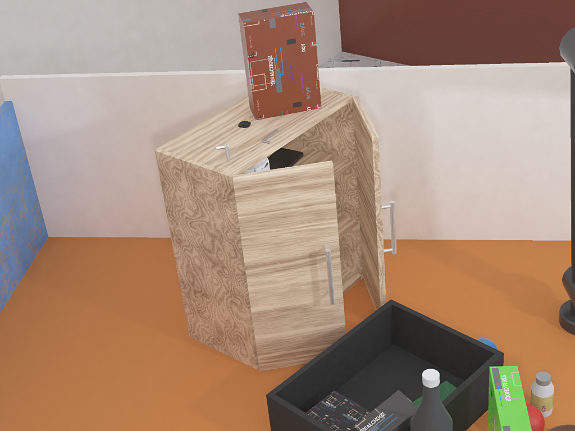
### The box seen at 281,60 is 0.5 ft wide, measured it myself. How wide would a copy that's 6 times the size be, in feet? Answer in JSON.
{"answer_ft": 3}

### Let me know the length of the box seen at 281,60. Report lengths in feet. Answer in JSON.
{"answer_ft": 0.7}

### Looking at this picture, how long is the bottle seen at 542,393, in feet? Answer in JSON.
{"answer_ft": 0.3}

